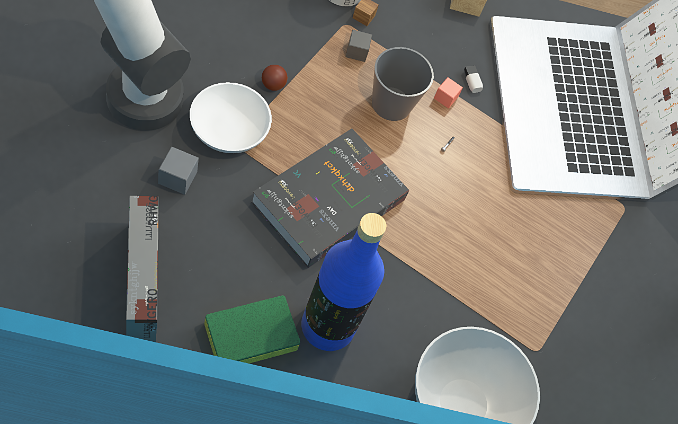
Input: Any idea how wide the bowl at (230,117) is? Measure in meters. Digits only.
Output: 0.12
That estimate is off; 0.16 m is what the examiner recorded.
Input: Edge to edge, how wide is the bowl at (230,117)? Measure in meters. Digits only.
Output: 0.16
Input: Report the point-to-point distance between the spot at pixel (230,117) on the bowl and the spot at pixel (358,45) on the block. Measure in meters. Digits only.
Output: 0.32
